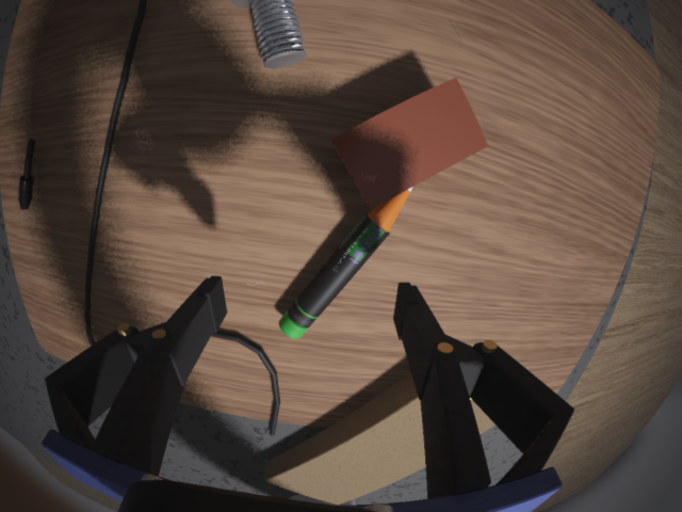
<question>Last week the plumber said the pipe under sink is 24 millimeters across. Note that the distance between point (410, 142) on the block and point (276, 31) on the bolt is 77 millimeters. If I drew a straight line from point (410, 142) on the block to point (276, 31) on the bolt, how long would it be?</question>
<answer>77 millimeters</answer>
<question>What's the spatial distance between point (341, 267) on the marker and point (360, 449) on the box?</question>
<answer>approximately 161 millimeters</answer>
